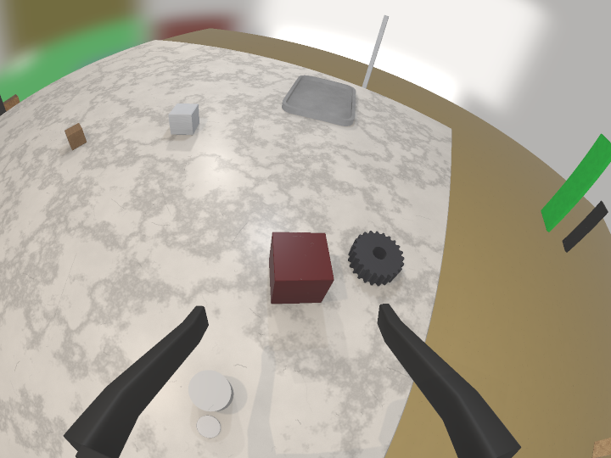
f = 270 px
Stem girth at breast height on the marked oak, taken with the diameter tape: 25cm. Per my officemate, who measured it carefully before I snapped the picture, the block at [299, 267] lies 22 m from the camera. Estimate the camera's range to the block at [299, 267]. It looks closer to 22cm, so I'd double-check that 22 m.
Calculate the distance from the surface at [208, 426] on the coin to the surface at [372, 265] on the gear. about 21.7cm
